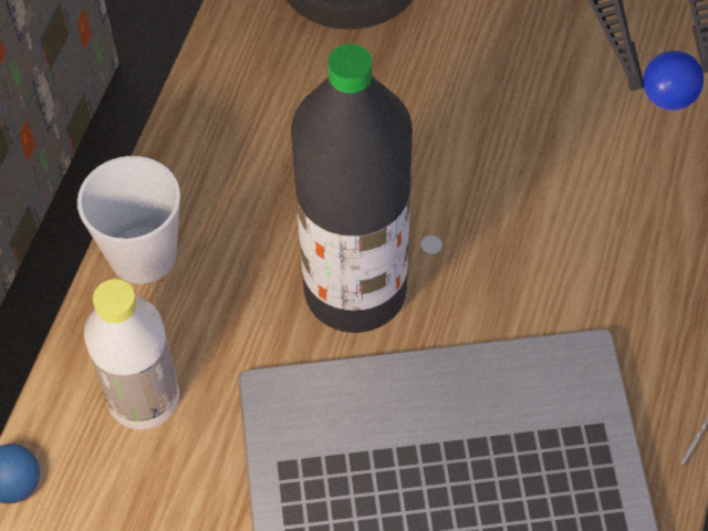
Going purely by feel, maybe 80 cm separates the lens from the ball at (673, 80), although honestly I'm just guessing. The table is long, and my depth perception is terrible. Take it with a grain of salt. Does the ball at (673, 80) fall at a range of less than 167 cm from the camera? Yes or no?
yes
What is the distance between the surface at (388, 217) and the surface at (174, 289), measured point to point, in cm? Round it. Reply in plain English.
The surface at (388, 217) and the surface at (174, 289) are 25 cm apart.
